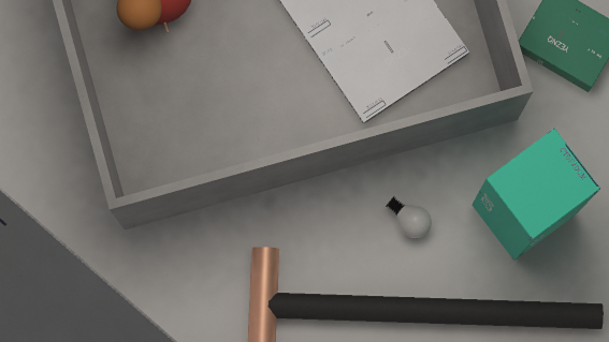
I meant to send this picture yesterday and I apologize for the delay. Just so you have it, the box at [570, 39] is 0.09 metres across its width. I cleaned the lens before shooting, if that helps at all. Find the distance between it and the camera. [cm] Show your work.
Real size ≈ 9.0 cm (from the question)
Edge pixels: (533, 17), (607, 60)
Size in pixels = sqrt((607 - 533)^2 + (60 - 17)^2) = 86 px
Focal length ≈ 2330 px
Depth = focal length * real size / size in pixels = 2330 * 9.0 / 86 = 243.8 cm
